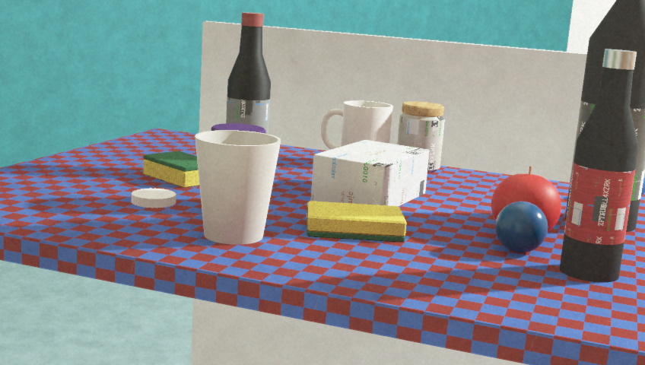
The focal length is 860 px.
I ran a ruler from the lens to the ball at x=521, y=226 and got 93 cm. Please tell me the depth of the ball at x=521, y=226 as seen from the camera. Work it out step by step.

Depth = 93.0 cm (as stated)
So the depth is 93.0 cm.
